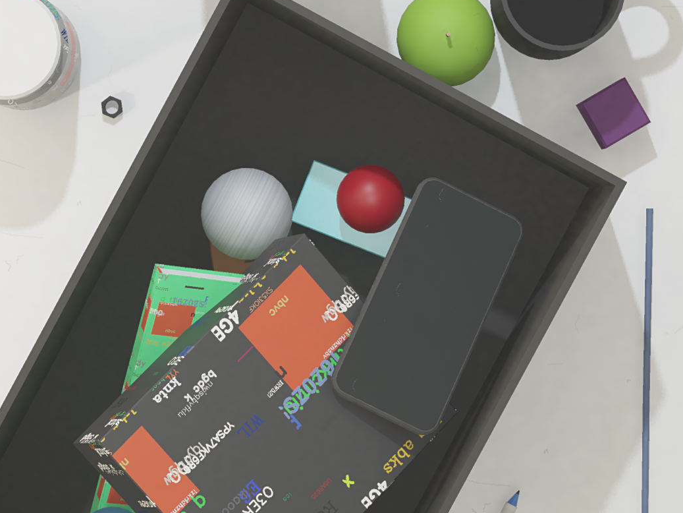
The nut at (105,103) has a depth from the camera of 1.82 meters.
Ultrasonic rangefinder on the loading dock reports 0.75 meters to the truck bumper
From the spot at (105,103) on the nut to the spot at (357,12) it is 0.17 meters.
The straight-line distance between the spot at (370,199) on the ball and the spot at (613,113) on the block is 0.17 meters.
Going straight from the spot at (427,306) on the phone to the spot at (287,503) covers 0.14 meters.
